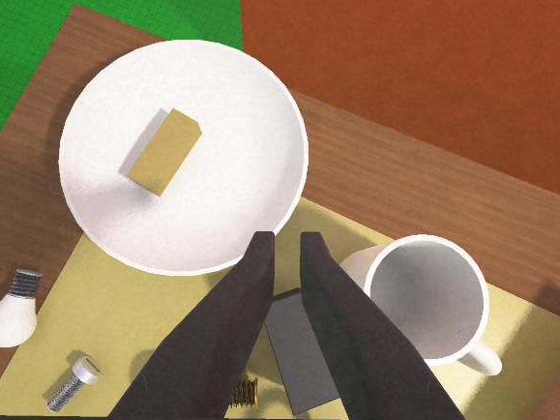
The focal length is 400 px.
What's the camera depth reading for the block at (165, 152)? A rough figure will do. approximately 0.28m
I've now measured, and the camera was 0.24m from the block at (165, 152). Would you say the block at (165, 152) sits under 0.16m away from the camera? nope
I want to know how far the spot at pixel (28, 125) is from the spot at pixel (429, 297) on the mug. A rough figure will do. approximately 0.28m
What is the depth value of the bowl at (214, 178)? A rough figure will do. approximately 0.26m
